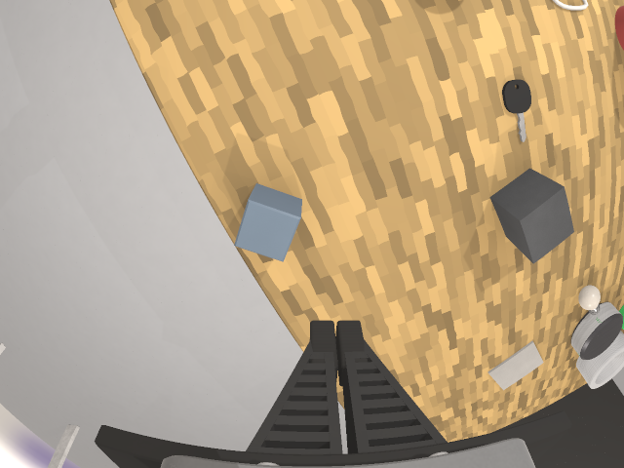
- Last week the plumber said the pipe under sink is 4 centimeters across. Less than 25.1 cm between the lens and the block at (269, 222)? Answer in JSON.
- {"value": true}
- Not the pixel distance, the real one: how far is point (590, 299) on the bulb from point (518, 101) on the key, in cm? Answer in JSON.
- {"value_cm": 25.2}
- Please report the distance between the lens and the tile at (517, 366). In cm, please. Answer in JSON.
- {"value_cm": 33.6}
